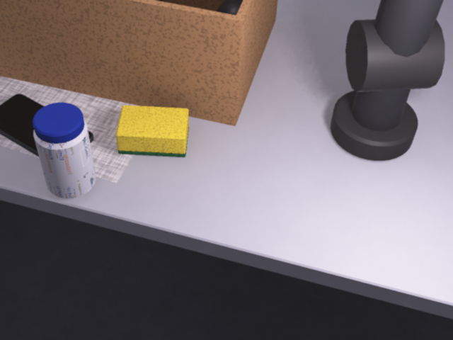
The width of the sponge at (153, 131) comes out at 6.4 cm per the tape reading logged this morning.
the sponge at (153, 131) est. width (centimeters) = 6.4
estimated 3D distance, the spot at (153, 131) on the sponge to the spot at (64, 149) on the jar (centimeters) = 13.5
